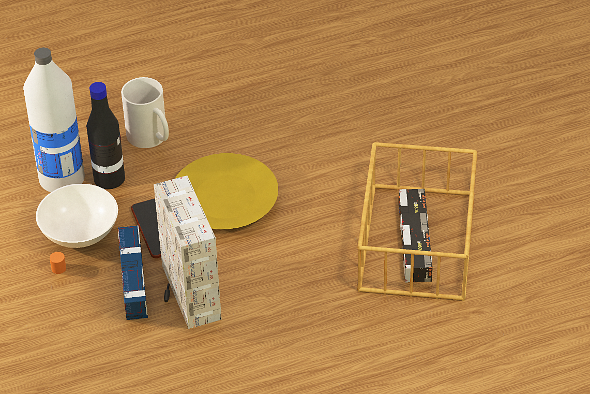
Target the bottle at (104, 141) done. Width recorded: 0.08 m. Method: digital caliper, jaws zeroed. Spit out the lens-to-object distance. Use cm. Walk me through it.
Actual size ≈ 8.0 cm, as given
Endpoints: (88, 137), (119, 133)
Apparent size = √((119 − 88)² + (137 − 133)²) = 31 px
Focal length ≈ 1790 px
Distance from the camera = focal length × actual size / apparent size = 1790 × 8.0 / 31 = 461.9 cm
